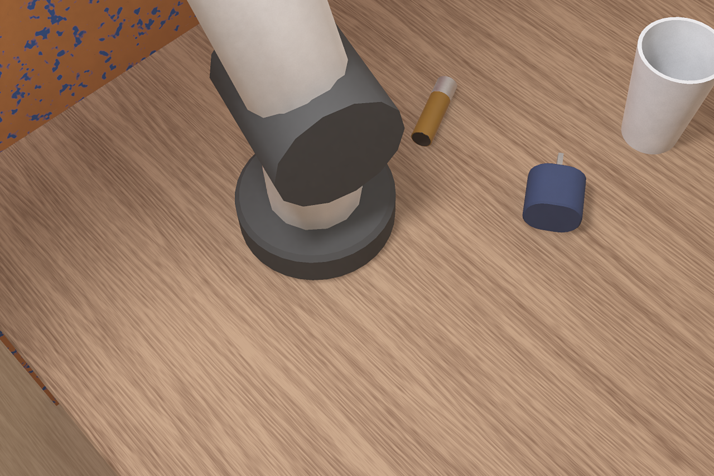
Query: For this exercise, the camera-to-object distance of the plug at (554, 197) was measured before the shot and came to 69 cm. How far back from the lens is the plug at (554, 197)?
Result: 69 cm
